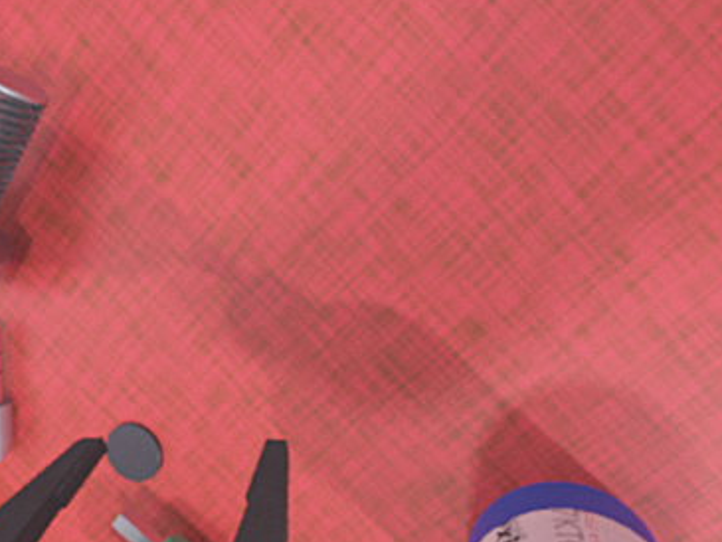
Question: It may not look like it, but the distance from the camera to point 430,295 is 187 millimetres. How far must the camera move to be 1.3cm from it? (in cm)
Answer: 17.4cm

